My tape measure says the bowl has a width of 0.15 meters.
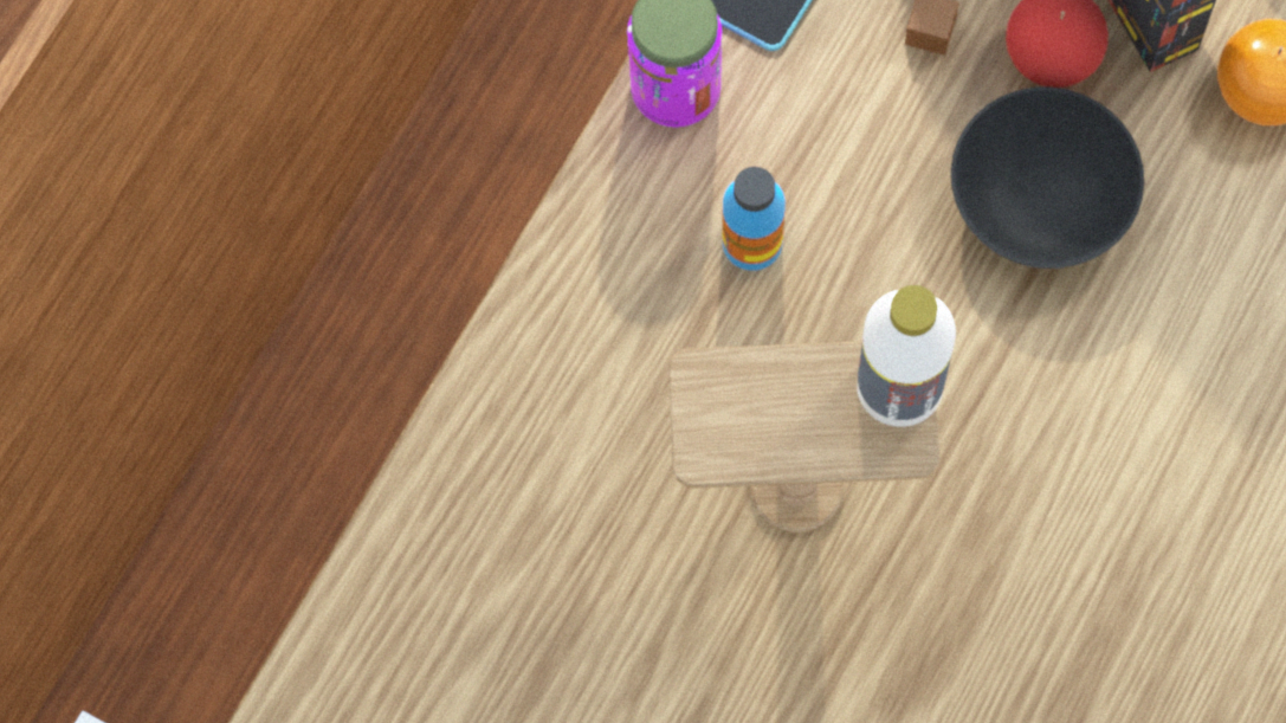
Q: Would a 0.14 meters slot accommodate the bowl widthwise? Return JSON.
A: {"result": false}
